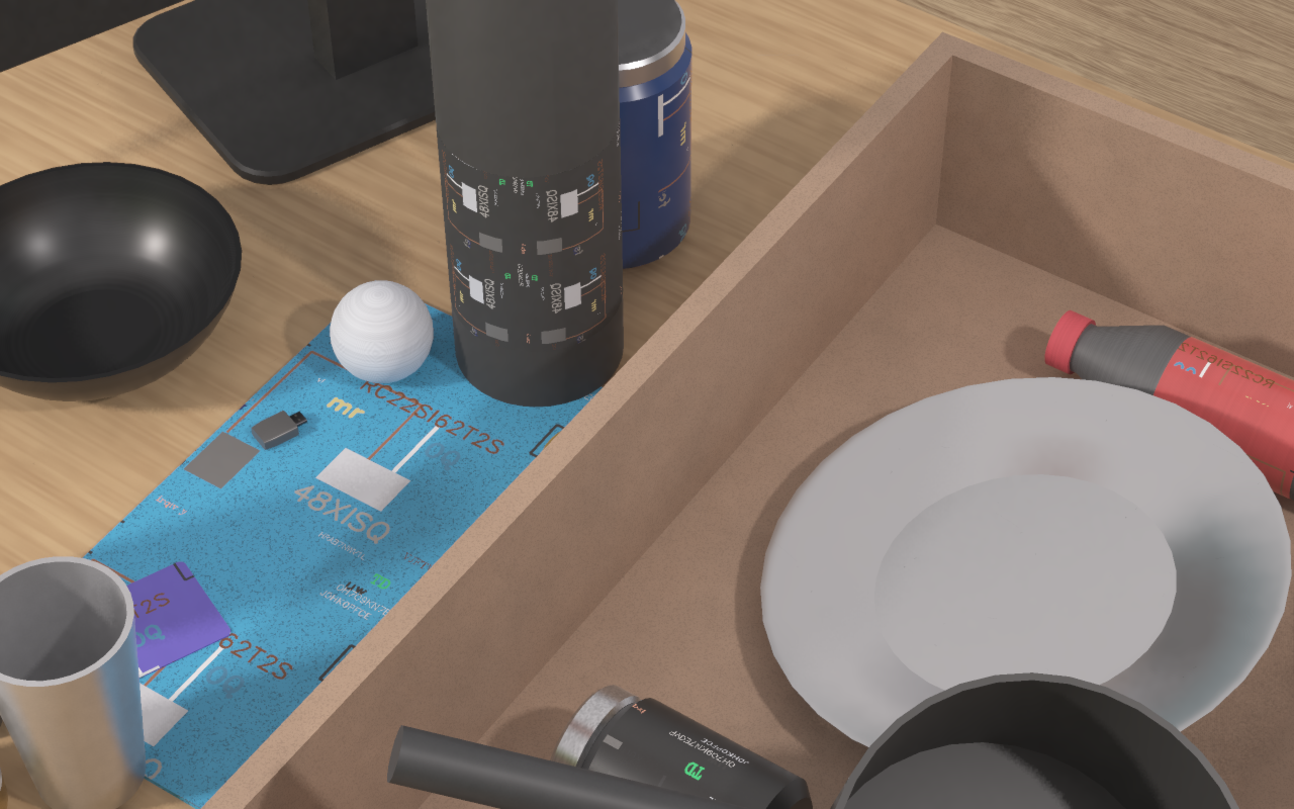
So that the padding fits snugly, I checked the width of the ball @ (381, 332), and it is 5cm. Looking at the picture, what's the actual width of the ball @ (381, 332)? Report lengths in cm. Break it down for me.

Actual size ≈ 5.0 cm (given)
No estimate is needed, so the answer is 5.0 cm.
